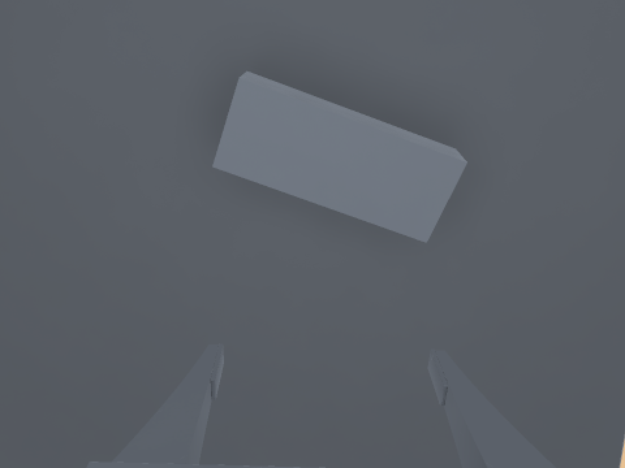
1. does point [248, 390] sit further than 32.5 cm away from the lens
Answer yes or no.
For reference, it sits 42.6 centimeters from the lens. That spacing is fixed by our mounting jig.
Yes.
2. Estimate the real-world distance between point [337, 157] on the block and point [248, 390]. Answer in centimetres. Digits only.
21.5
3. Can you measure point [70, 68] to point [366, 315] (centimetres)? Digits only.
26.1
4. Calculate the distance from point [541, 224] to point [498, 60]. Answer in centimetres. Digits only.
11.4
